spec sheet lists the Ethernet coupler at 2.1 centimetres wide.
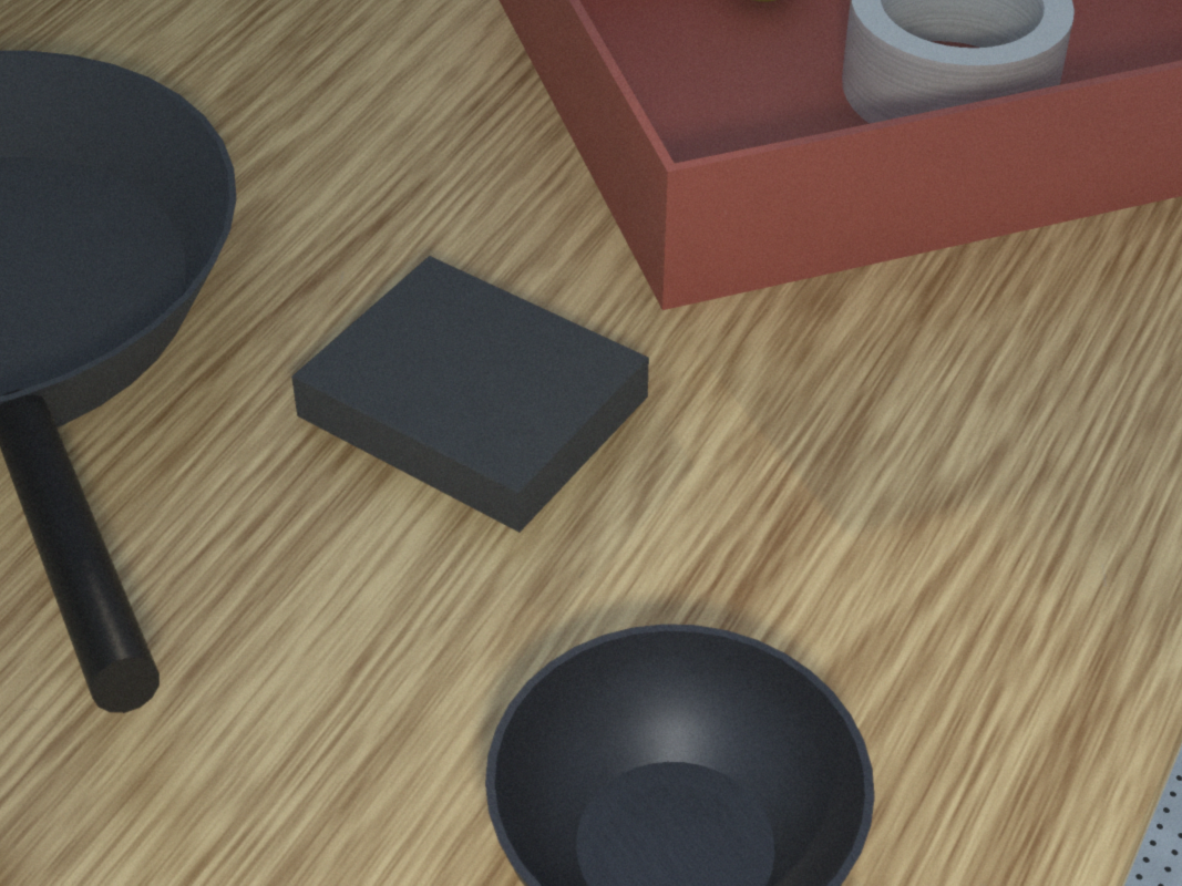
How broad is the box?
11.4 centimetres
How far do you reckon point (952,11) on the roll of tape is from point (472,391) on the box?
35.2 centimetres
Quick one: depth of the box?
77.3 centimetres
